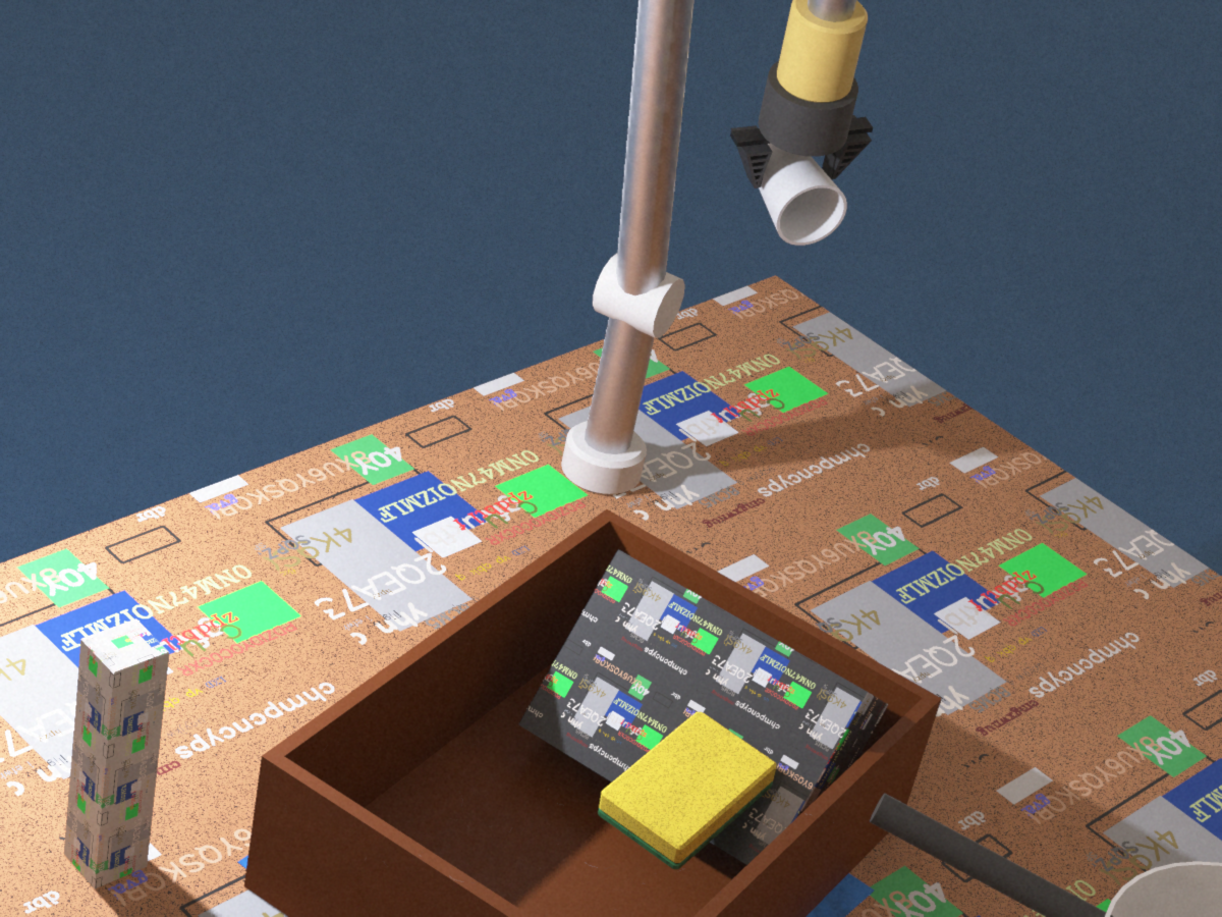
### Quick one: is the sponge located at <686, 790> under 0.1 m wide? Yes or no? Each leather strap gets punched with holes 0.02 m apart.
yes

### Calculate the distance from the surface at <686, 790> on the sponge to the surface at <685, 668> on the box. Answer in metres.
0.11 m

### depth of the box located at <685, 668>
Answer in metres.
1.88 m

